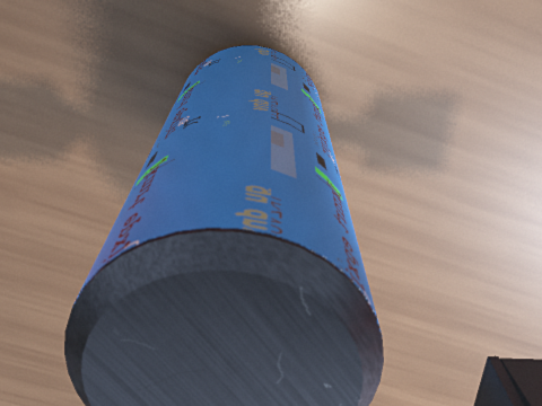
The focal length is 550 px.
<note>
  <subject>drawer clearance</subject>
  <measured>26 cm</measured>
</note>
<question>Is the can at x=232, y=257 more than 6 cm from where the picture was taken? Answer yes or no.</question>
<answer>Yes</answer>
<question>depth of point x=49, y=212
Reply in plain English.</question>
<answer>Maybe 23 cm.</answer>
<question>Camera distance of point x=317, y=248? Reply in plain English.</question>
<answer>Approximately 8 cm.</answer>
